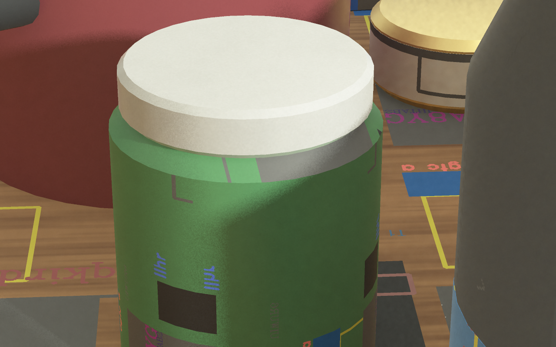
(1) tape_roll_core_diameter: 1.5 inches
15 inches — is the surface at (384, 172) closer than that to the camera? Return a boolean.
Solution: false
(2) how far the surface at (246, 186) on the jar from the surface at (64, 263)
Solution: ~5.8 inches
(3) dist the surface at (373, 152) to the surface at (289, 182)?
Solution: ~1.3 inches
